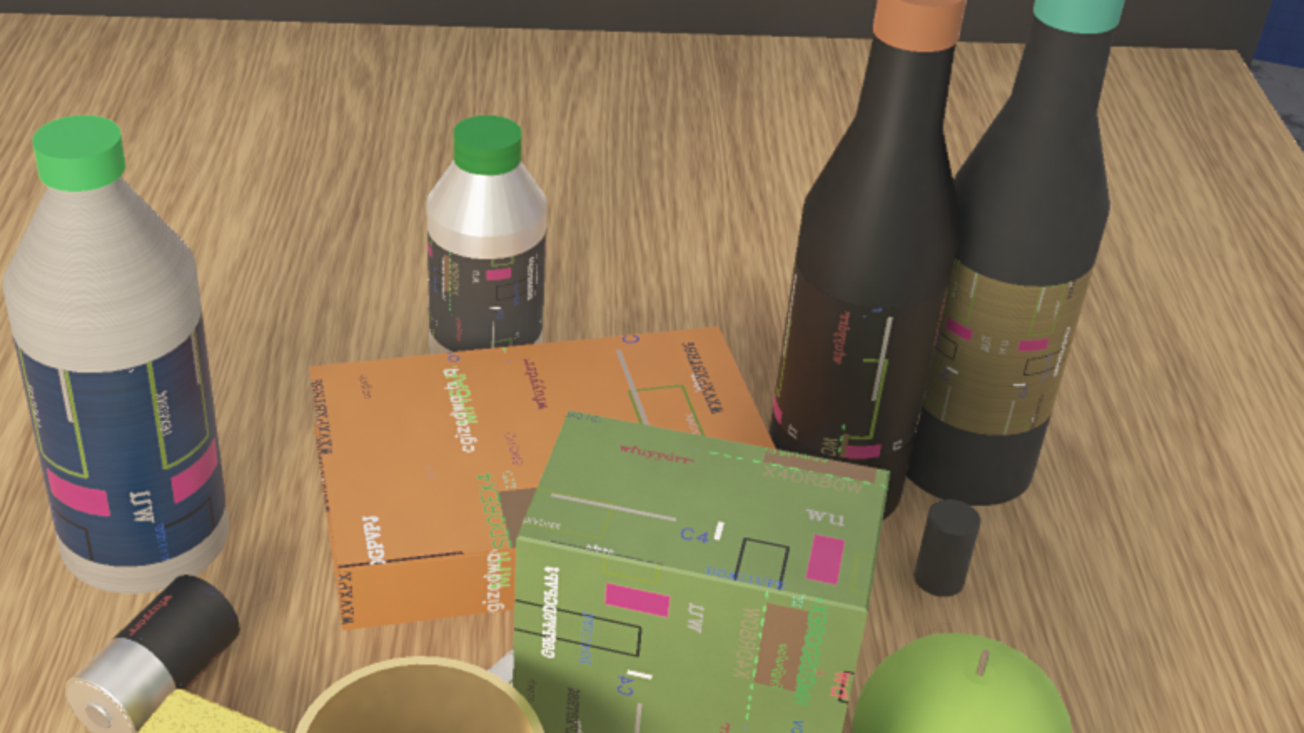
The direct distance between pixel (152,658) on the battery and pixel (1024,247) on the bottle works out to 35.8 cm.
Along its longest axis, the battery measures 6.8 cm.
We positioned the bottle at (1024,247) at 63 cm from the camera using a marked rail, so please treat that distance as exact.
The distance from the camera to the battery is 59.9 cm.
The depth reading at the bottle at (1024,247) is 63 cm.
